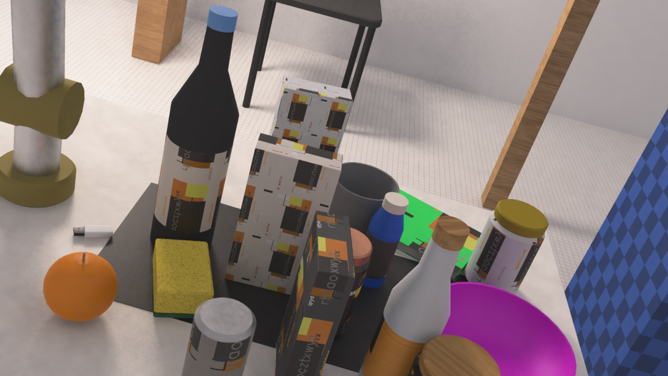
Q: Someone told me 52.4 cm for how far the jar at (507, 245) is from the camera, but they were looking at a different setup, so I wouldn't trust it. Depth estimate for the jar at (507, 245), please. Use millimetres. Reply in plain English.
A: Along the camera's viewing axis, the jar at (507, 245) is 900 millimetres out.
